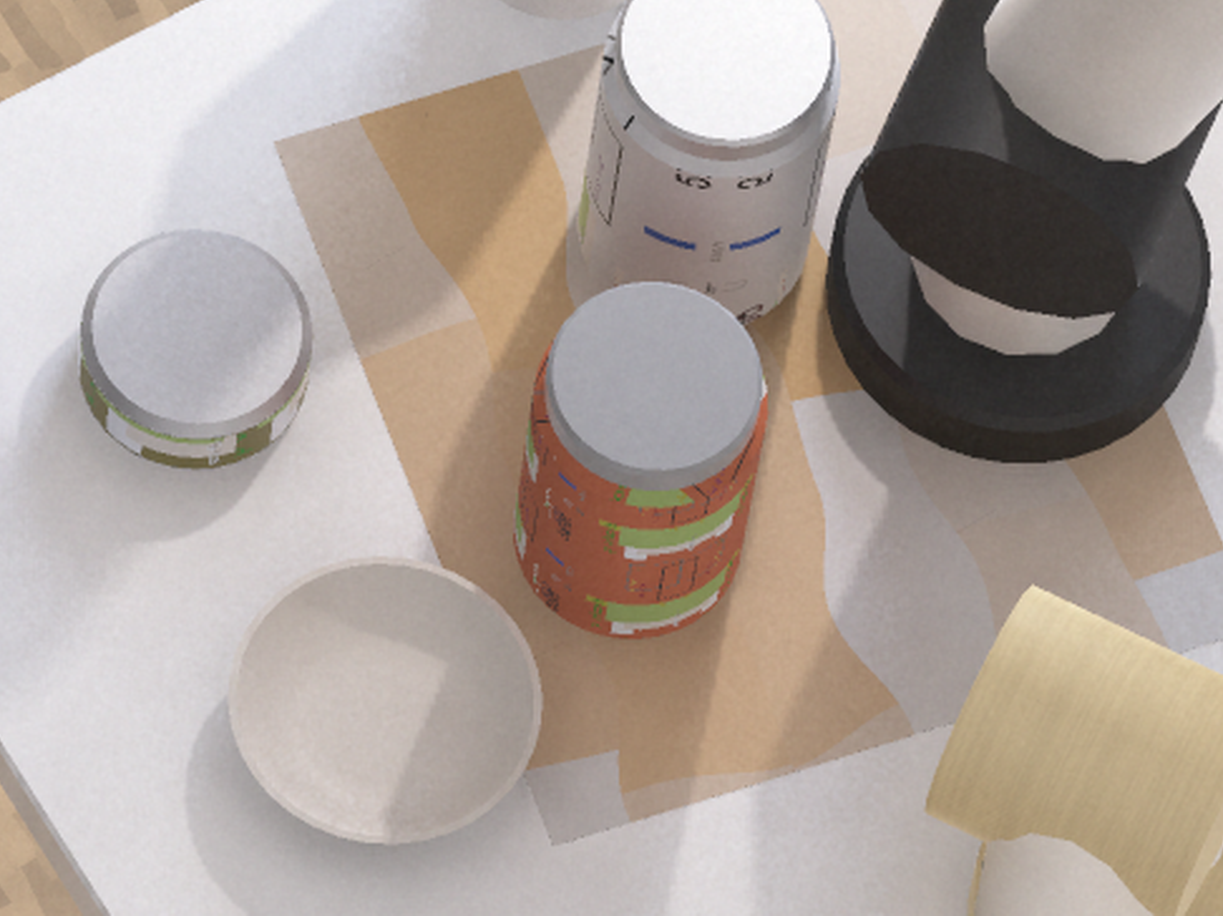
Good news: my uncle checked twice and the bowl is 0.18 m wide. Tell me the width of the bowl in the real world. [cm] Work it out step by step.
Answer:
Real size ~ 18.0 cm (from the question)
No estimate is needed, so the answer is 18.0 cm.
